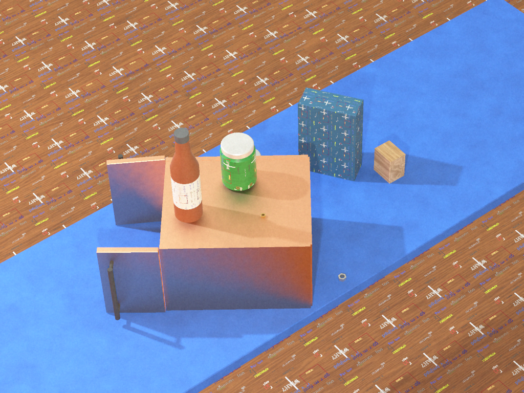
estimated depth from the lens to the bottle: 292 centimetres
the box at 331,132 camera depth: 328 centimetres
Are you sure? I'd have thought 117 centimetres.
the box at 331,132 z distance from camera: 328 centimetres
